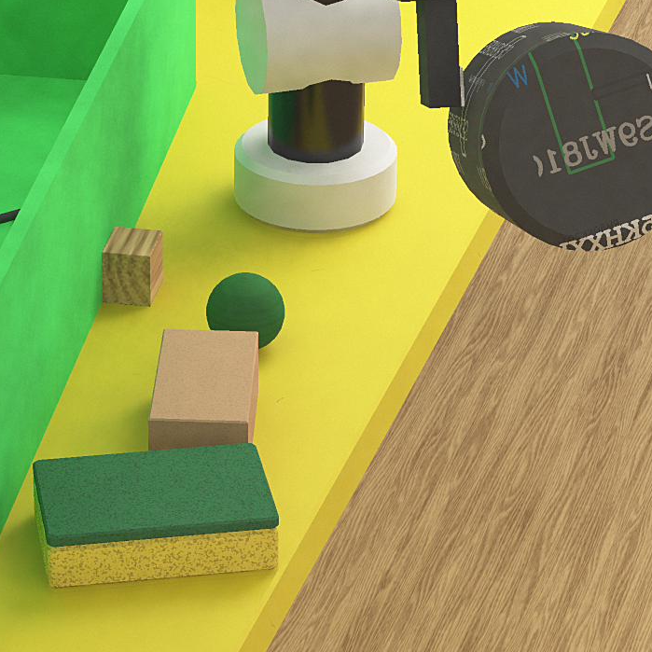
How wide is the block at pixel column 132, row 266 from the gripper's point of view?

0.03 m

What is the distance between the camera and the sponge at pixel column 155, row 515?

1.37 m

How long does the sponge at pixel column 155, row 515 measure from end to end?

0.11 m

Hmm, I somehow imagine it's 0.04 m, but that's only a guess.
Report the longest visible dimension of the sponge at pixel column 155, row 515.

0.11 m

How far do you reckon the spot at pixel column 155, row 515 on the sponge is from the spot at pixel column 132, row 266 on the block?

0.25 m

